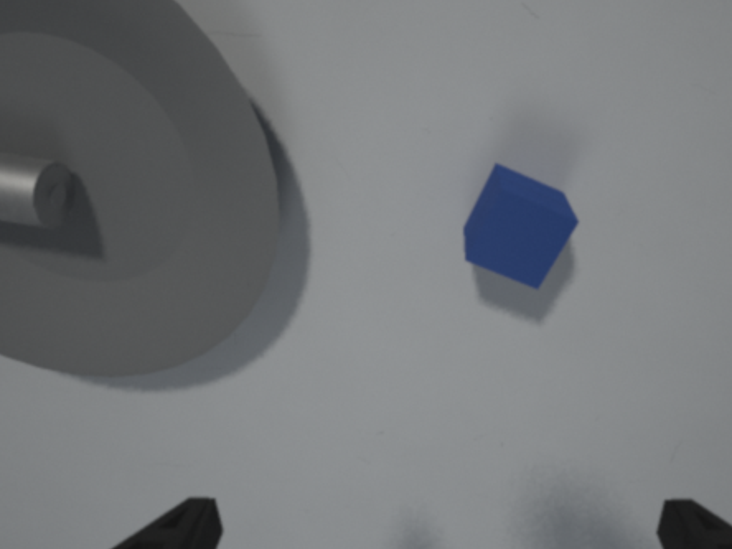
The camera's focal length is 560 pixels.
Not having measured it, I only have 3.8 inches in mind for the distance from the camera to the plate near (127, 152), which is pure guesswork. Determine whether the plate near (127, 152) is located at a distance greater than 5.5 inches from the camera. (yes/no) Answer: Yes.
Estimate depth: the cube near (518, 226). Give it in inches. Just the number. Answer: 7.8
